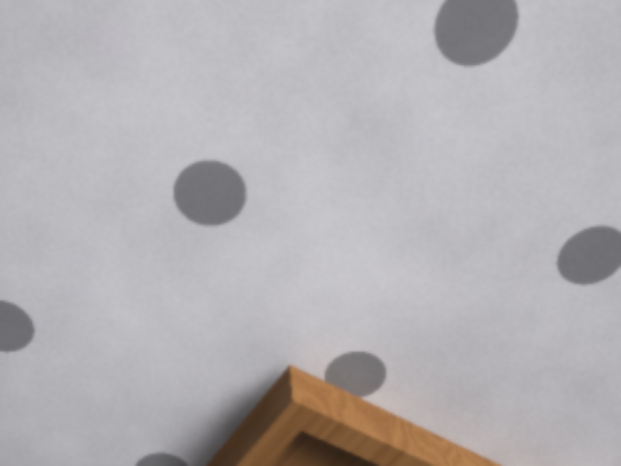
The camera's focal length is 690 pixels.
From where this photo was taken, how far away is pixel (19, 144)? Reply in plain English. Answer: I'd say 13.2 cm.
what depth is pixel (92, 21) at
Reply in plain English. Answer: Somewhere near 12.2 cm.
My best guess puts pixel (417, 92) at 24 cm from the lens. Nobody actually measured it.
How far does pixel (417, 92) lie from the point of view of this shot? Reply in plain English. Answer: It's 13.4 cm away.
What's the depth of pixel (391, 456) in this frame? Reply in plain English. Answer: Somewhere near 16.5 cm.
